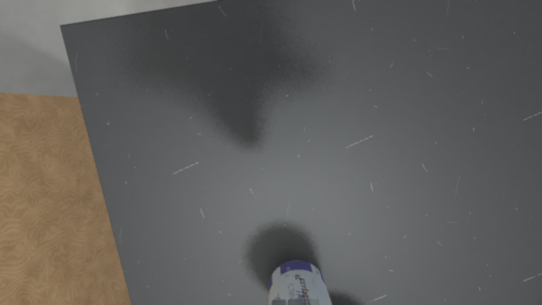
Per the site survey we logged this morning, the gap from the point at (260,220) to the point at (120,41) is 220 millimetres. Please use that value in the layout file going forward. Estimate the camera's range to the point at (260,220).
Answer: 287 millimetres.
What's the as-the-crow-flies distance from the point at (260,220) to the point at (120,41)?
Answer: 220 millimetres.
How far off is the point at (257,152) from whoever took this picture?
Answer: 276 millimetres.
